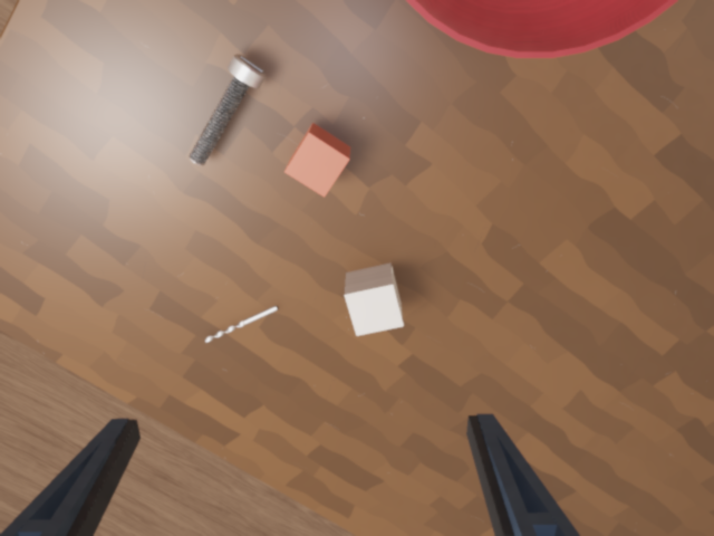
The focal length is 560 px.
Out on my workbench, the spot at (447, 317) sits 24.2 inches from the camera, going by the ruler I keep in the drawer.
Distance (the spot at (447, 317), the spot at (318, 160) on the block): 9.1 inches
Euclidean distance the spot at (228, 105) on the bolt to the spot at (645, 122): 15 inches
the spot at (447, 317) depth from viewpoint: 24.2 inches
